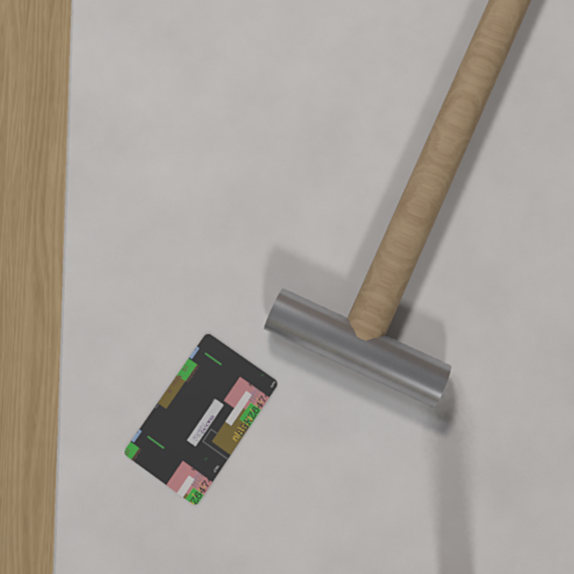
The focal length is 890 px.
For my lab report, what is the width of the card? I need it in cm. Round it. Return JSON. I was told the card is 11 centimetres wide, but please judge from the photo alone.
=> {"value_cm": 5}
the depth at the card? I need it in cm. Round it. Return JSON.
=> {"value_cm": 53}
